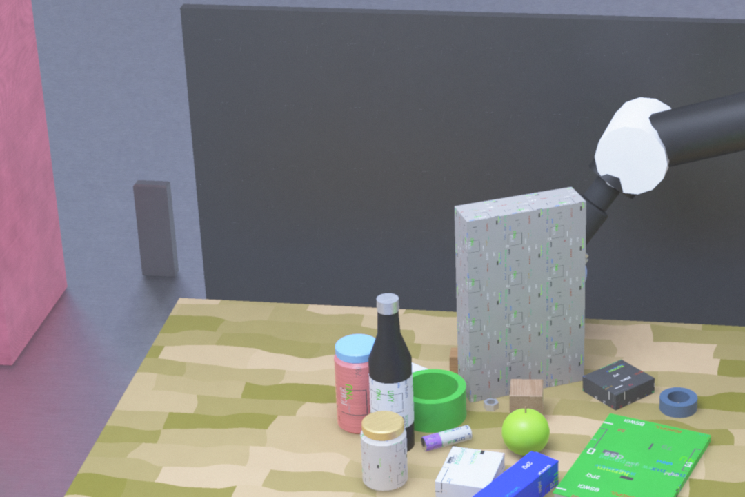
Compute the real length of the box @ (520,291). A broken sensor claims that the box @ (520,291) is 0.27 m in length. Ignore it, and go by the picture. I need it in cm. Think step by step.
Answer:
Depth ≈ 269.2 cm
Edges: (520, 195), (524, 378)
Apparent size = √((524 − 520)² + (378 − 195)²) = 183 px
Focal length ≈ 1870 px
True size = depth × apparent size ÷ focal length = 269.2 × 183 ÷ 1870 = 26.3 cm
